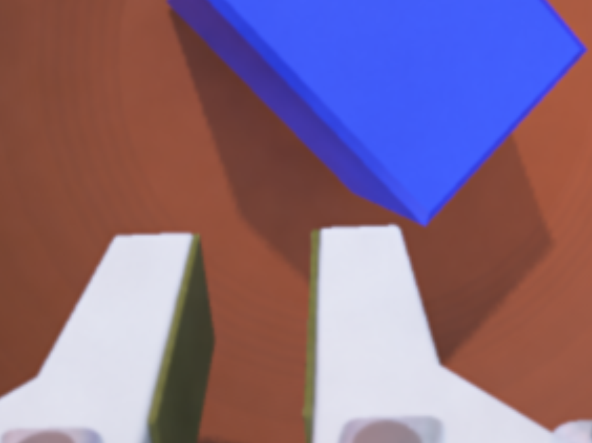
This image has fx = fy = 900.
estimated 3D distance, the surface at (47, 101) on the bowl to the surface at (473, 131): 5 cm
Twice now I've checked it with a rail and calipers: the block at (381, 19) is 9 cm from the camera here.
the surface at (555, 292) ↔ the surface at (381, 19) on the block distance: 6 cm
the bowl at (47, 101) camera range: 11 cm
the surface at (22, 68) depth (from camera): 11 cm
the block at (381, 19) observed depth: 9 cm
